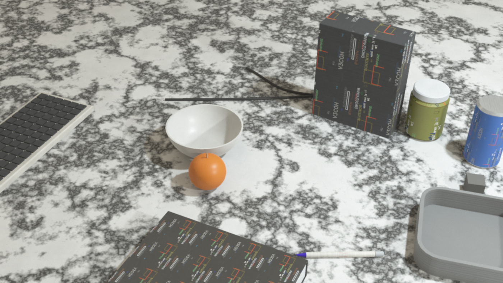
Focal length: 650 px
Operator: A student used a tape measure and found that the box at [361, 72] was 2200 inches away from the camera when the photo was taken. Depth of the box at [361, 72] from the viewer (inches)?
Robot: It looks closer to 47.9 inches, so I'd double-check that 2200 inches.
